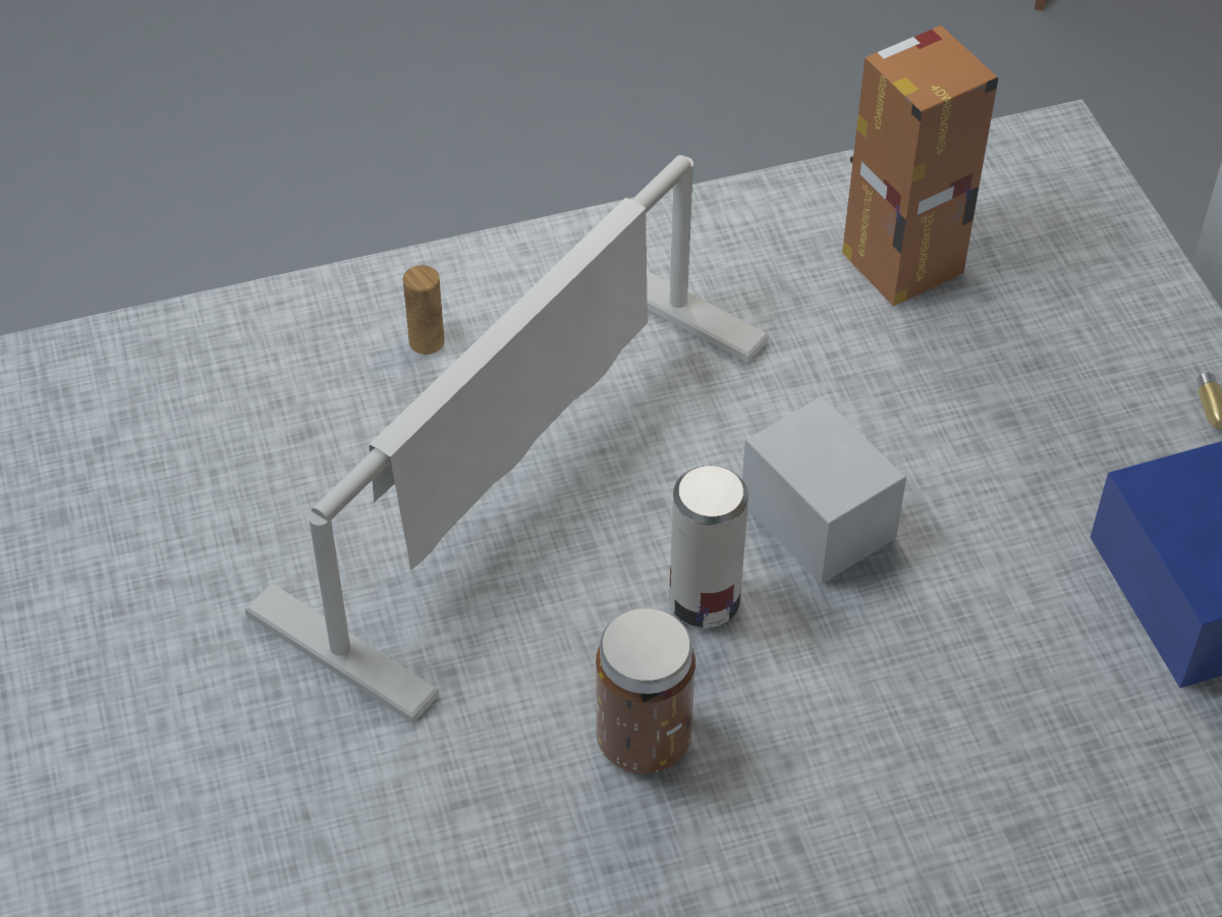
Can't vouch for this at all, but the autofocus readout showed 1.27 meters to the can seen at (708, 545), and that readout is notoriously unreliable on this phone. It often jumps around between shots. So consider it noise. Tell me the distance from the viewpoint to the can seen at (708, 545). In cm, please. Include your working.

Physical size ≈ 5.1 cm
Endpoints: (671, 544), (743, 549)
Size in pixels = √((743 - 671)² + (549 - 544)²) = 72 px
Focal length ≈ 2250 px
Distance = focal length × physical size / size in pixels = 2250 × 5.1 / 72 = 159.4 cm
